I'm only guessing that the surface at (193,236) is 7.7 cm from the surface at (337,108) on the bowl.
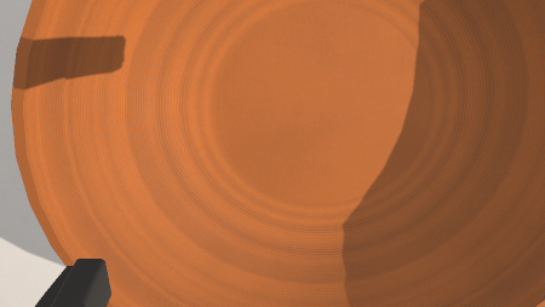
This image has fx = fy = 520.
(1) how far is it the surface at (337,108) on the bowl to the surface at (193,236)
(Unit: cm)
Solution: 6.9 cm
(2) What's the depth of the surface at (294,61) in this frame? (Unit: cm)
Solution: 17 cm
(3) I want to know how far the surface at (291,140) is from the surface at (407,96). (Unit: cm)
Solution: 4.3 cm
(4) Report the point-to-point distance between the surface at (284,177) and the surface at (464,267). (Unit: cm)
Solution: 7.1 cm
